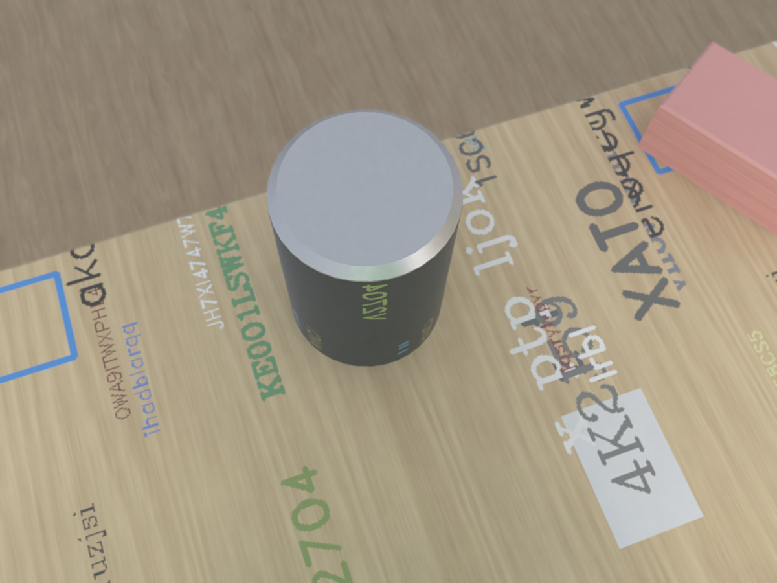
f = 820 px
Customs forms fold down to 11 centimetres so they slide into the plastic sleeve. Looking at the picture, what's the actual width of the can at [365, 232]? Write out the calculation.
Distance from the camera ≈ 30.9 cm
Edge pixels: (269, 217), (451, 256)
Apparent size = √((451 − 269)² + (256 − 217)²) = 186 px
Actual size = distance from the camera × apparent size ÷ focal length = 30.9 × 186 ÷ 820 = 7.0 cm
